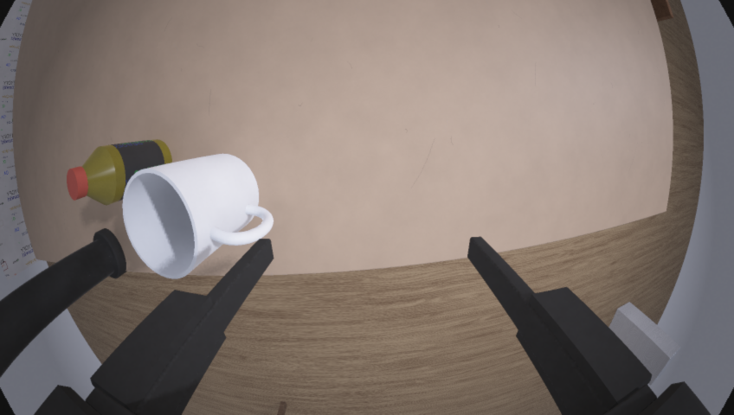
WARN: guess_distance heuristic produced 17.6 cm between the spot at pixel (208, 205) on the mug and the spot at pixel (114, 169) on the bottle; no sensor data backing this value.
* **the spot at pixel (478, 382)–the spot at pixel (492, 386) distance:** 22.7 cm
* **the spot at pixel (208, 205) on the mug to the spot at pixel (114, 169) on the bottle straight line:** 12.7 cm
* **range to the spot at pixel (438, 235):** 27 cm
